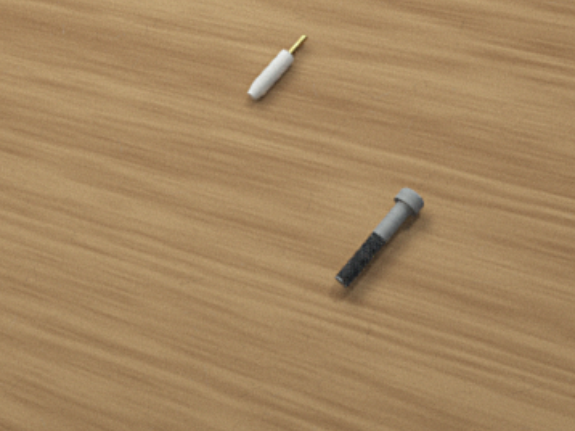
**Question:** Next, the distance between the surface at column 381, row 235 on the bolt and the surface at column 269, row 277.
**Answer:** Approximately 0.068 m.

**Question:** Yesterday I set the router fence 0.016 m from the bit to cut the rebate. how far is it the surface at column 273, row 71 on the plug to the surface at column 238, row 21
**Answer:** Approximately 0.055 m.

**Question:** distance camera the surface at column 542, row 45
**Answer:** Approximately 0.422 m.

